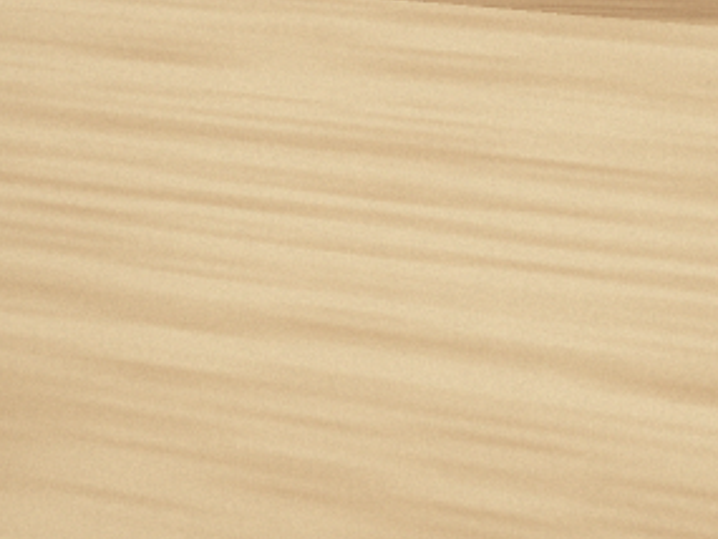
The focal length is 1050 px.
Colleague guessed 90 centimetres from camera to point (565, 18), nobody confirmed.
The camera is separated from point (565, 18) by 21.3 centimetres.
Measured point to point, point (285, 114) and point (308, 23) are 2.5 centimetres apart.
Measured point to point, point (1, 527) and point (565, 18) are 14 centimetres apart.
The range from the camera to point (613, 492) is 15.5 centimetres.
